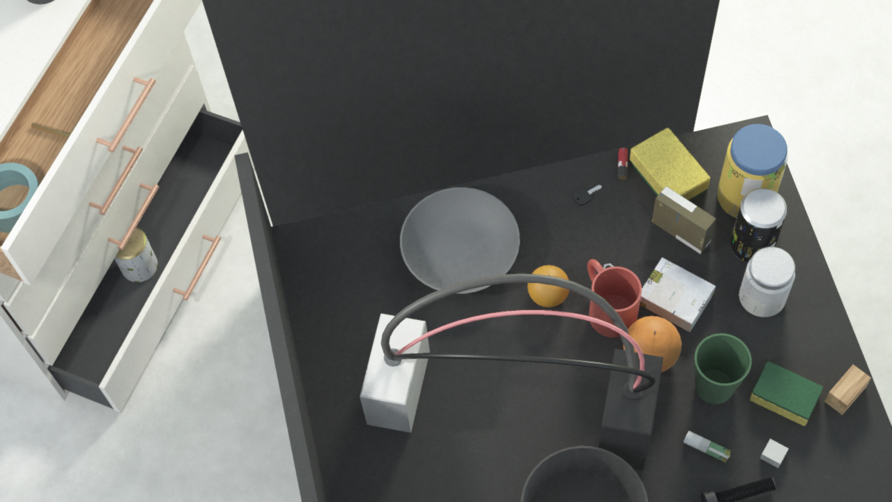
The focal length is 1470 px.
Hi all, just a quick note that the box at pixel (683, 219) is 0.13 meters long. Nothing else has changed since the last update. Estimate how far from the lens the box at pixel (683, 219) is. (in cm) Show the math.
Physical size ≈ 13.0 cm (as stated)
Edge pixels: (655, 201), (711, 238)
Size in the image = √((711 − 655)² + (238 − 201)²) = 67 px
Distance = focal length × physical size ÷ size in the image = 1470 × 13.0 ÷ 67 = 285.2 cm
